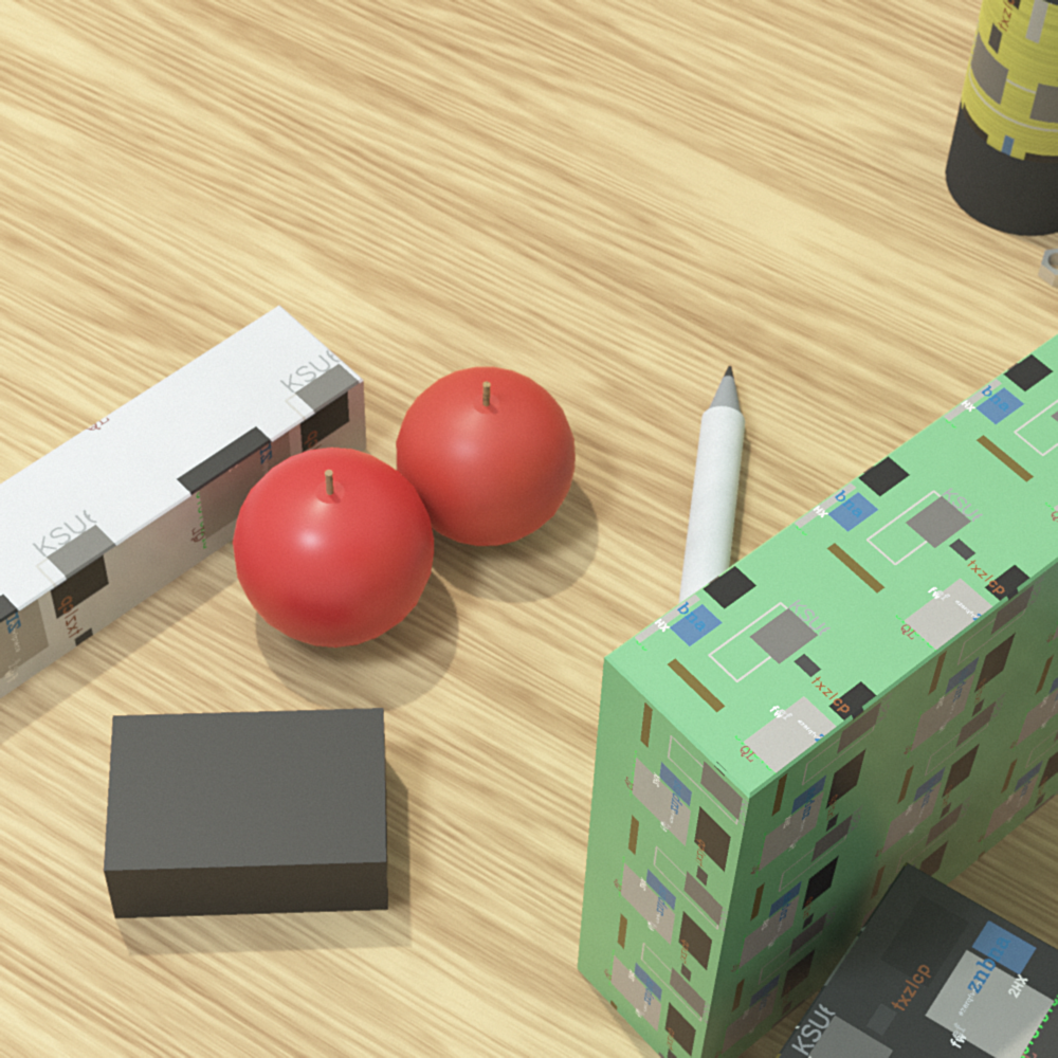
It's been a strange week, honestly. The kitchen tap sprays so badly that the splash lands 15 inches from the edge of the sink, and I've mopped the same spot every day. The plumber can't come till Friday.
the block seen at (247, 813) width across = 3.4 inches
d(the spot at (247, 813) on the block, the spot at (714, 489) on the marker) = 8.2 inches
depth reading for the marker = 34.3 inches
